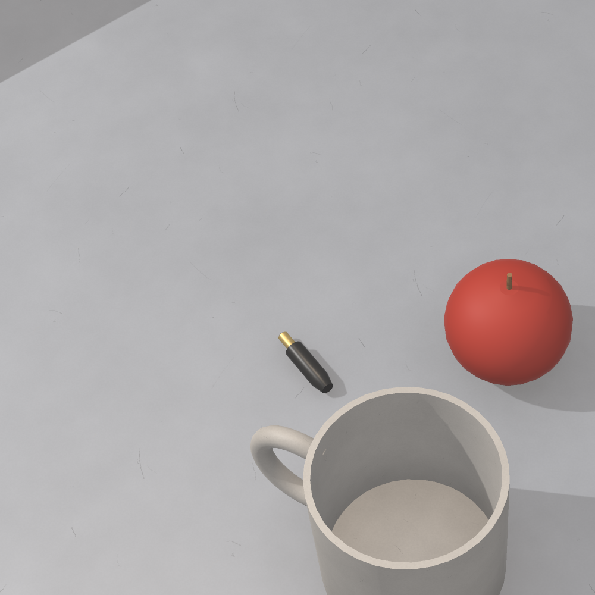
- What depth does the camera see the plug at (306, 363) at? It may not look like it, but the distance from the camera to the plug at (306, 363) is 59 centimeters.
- The distance from the camera to the plug at (306, 363) is 59 centimeters.
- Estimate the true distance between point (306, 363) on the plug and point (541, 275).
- In the real scene, point (306, 363) on the plug and point (541, 275) are separated by 10.5 centimeters, point to point.
